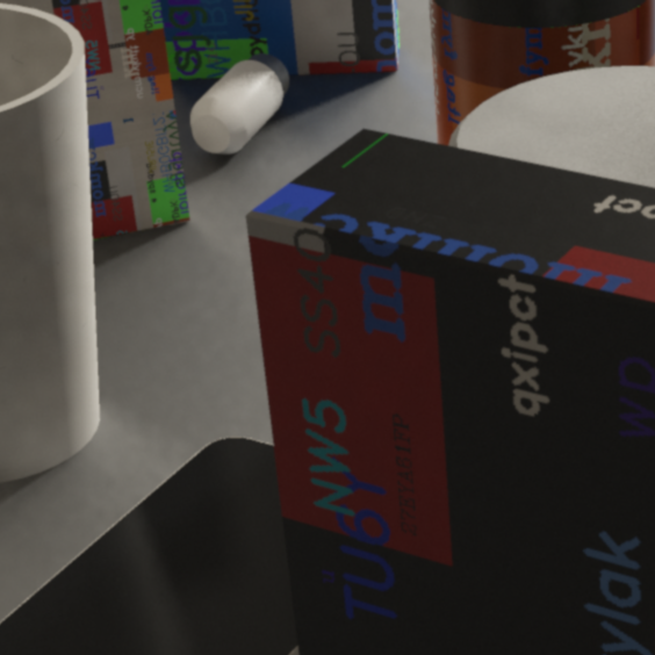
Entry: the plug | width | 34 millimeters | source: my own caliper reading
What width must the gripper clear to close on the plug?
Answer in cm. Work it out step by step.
Actual span ≈ 3.4 cm (from the question)
No estimate is needed, so the answer is 3.4 cm.
